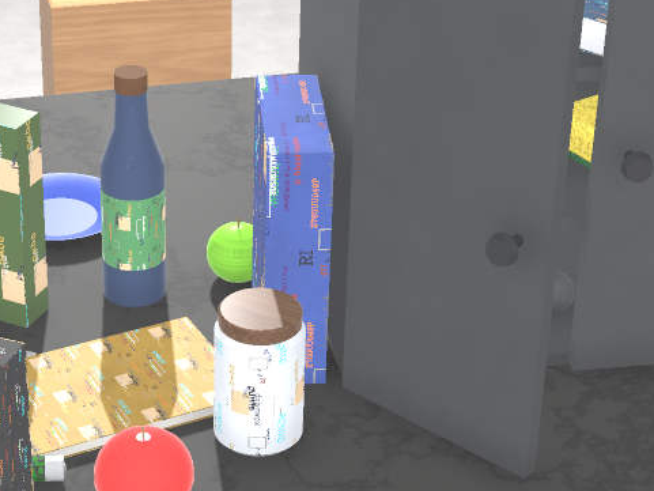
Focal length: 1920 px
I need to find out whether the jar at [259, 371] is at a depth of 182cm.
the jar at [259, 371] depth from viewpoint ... 158cm
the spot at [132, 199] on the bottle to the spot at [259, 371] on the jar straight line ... 27cm
